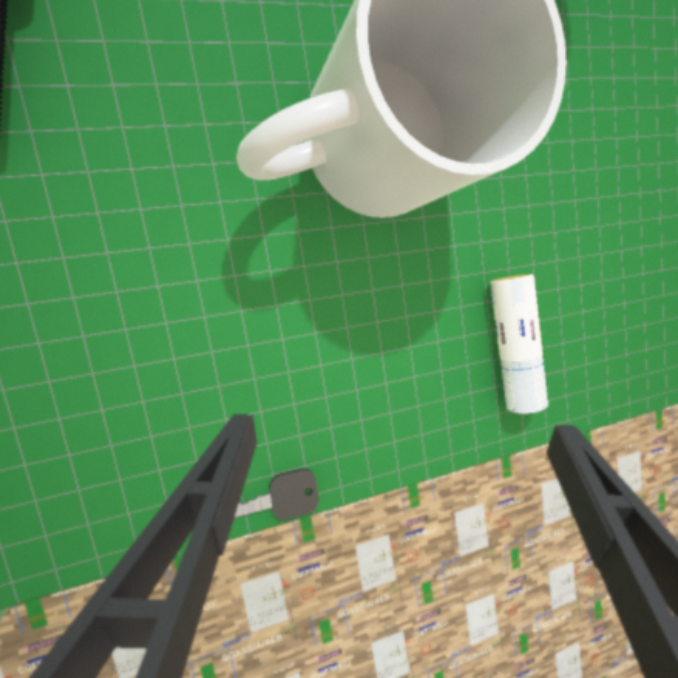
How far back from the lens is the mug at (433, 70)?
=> Around 20cm
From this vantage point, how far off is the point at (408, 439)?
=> Around 23.1cm
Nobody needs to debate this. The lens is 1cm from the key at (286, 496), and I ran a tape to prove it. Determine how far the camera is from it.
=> 1cm can't be right. It looks like about 21.4cm.
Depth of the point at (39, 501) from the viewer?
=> Around 19.1cm
